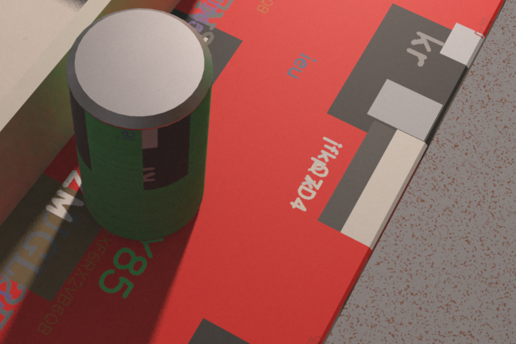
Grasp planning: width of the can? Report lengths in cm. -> 6.4 cm
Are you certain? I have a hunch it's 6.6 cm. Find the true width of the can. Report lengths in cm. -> 6.4 cm
